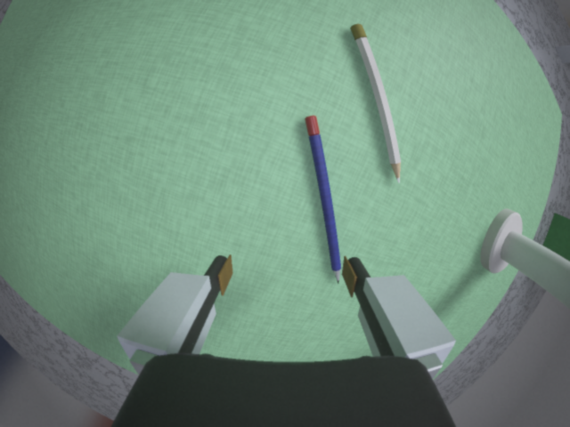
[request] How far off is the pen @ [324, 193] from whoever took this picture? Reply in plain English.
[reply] Depth: 16 centimetres.
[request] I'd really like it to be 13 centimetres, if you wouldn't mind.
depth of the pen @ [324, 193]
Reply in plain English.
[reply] About 16 centimetres.
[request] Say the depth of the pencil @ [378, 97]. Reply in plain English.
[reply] About 14 centimetres from the camera.
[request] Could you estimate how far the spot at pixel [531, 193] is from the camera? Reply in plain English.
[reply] The depth is 19 centimetres.
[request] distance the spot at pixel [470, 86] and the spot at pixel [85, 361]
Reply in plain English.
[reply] My estimate is 265 centimetres.
